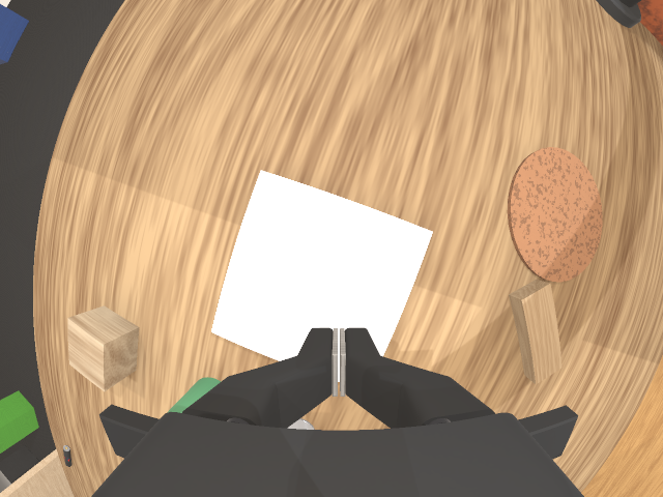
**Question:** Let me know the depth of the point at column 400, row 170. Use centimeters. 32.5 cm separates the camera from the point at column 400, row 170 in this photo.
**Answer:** 32.5 centimeters.

